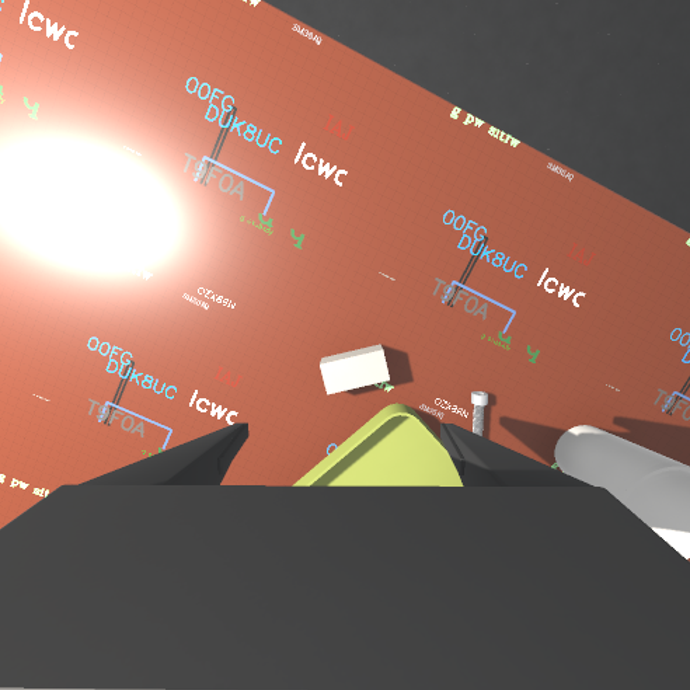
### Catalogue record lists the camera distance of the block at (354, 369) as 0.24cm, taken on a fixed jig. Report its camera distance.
It looks closer to 30.5cm, so I'd double-check that 0.24cm.

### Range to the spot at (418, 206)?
30.1cm

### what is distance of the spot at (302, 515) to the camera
6.9cm

